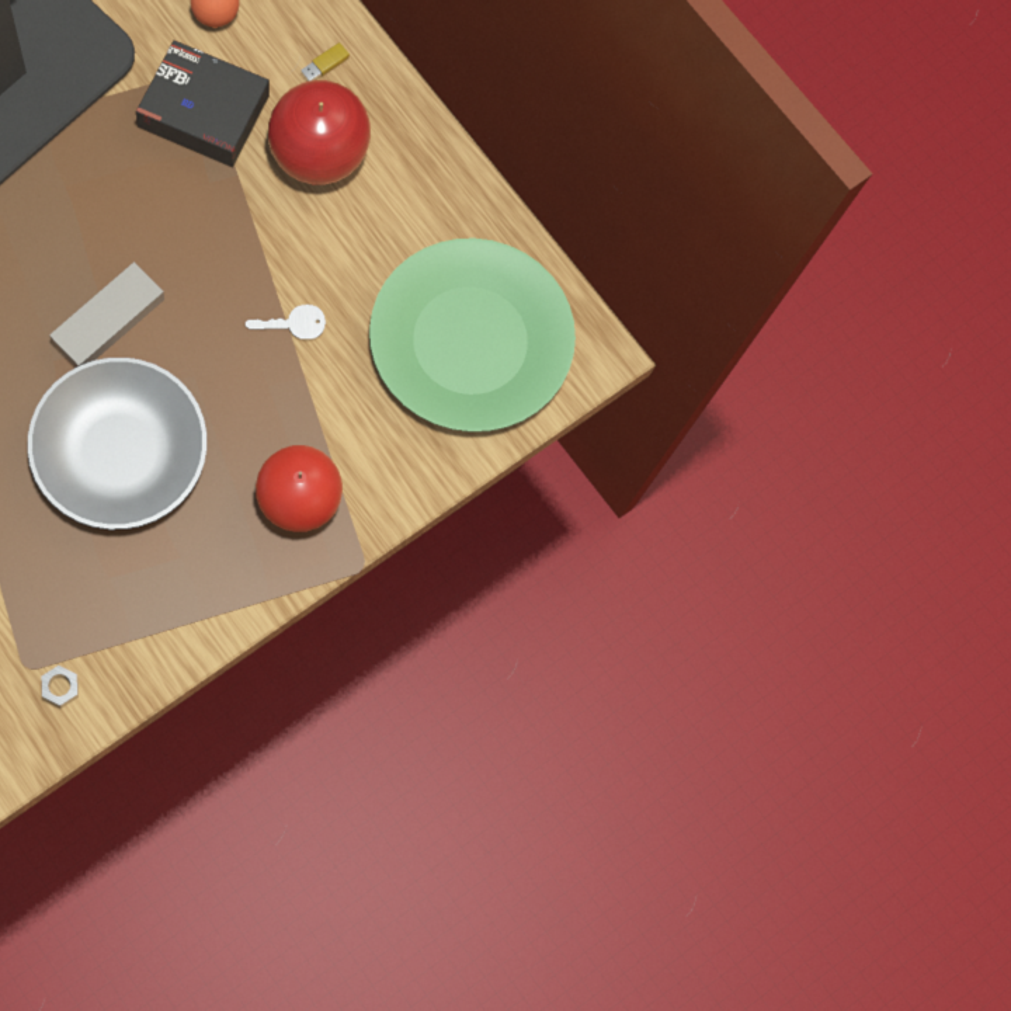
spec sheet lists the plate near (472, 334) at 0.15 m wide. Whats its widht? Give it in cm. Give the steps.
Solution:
Actual size = 15.0 cm (your figure)
There's nothing to calculate: the width is 15.0 cm.
